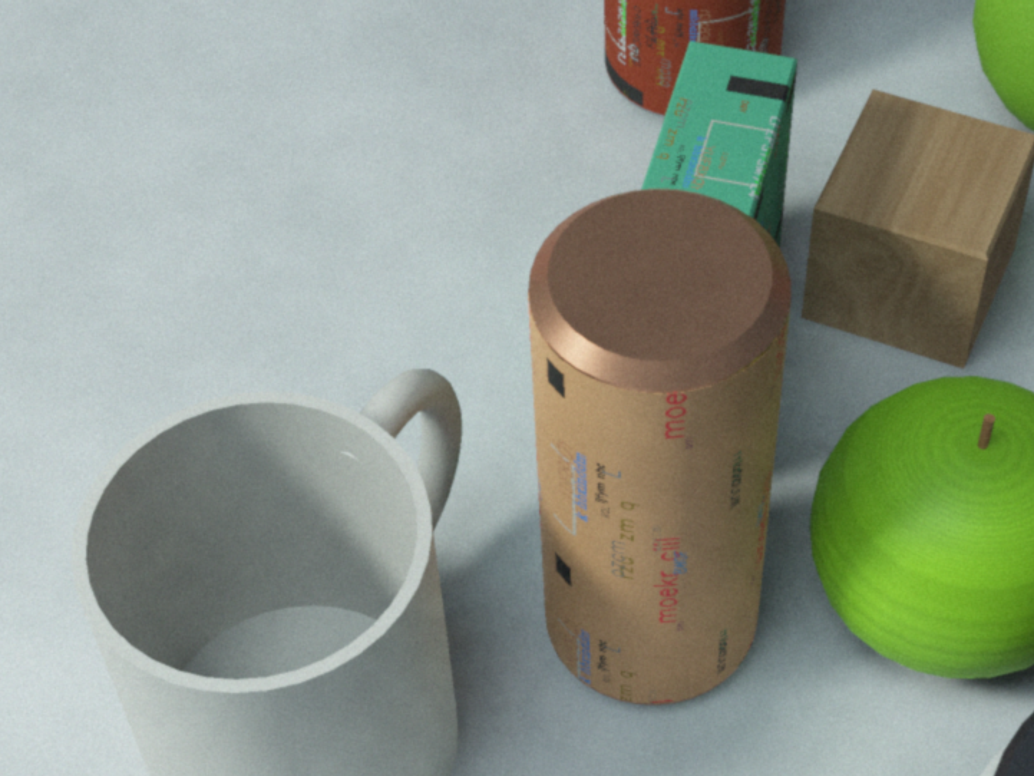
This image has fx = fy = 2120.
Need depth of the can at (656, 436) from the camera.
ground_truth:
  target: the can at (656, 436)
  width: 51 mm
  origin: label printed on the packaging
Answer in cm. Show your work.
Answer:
Actual span ≈ 5.1 cm, as given
Edges: (537, 446), (775, 446)
Span in pixels = 775 - 537 = 238 px
Distance from the camera = focal length · actual span / span in pixels = 2120 · 5.1 / 238 = 45.4 cm
